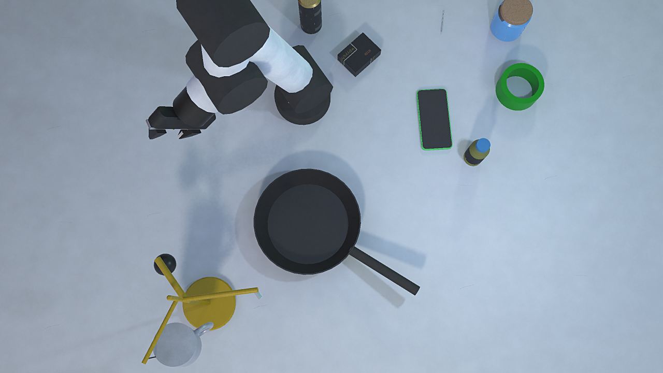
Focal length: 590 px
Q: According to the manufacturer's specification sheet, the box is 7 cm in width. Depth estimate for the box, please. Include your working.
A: Physical size = 7.0 cm (given)
Edge pixels: (345, 67), (372, 42)
Size in pixels = sqrt((372 - 345)**2 + (67 - 42)**2) = 37 px
Distance = focal length * physical size / size in pixels = 590 * 7.0 / 37 = 111.6 cm
